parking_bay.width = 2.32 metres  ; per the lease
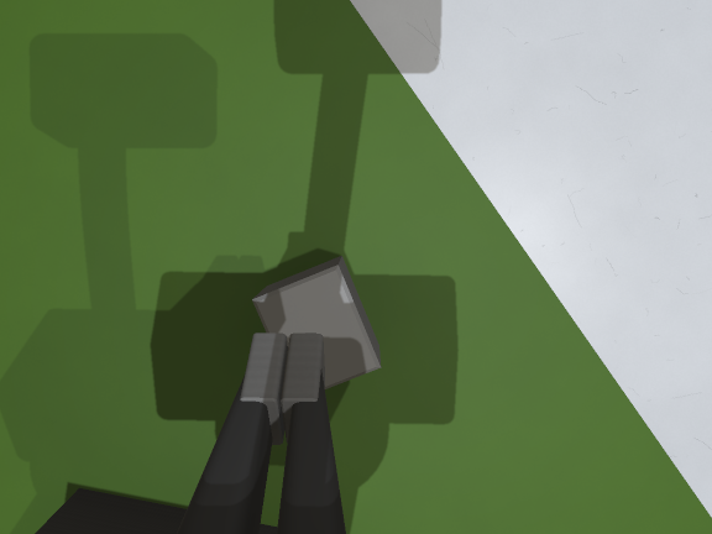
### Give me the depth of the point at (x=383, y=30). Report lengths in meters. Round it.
0.23 metres.

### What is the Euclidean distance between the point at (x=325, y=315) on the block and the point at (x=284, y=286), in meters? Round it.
0.02 metres.

